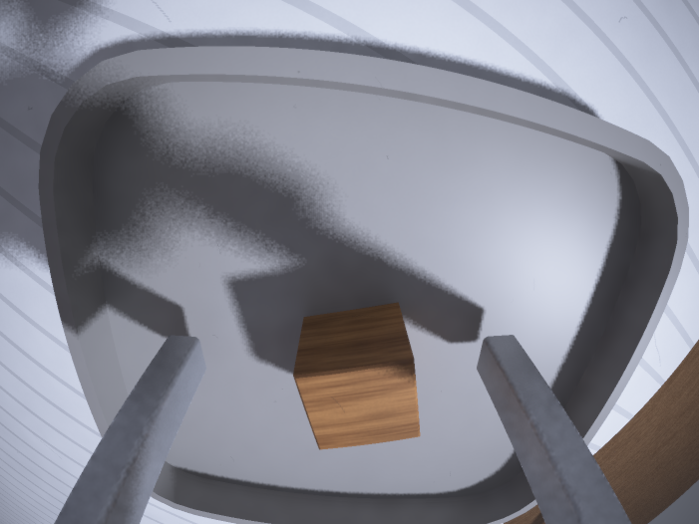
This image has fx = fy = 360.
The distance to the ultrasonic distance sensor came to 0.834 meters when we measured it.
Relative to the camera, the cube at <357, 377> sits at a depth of 0.094 meters.
